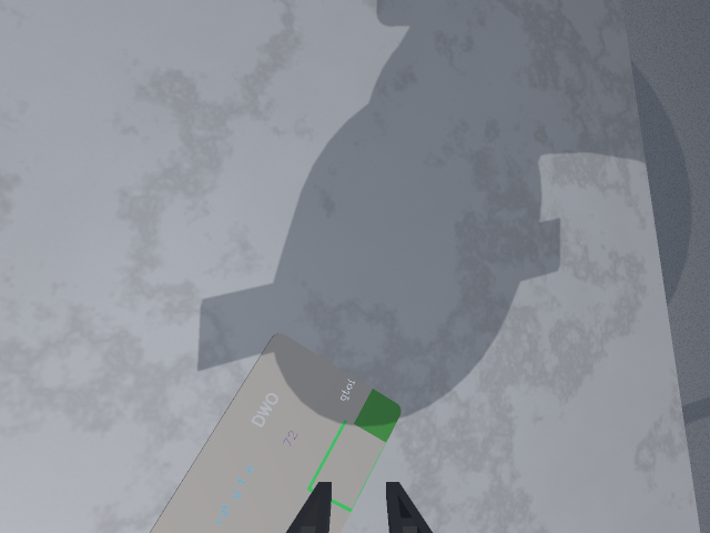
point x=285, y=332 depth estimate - 0.139m.
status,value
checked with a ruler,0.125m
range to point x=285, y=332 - 0.125m.
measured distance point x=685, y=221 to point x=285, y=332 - 1.65m.
